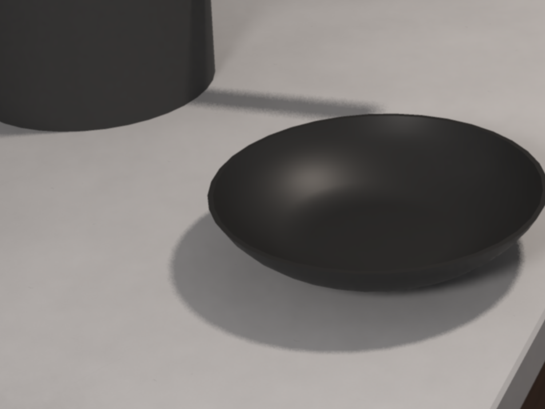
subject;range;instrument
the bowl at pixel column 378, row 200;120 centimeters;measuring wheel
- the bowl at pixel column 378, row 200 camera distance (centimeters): 120
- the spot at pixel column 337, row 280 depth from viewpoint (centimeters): 103.1
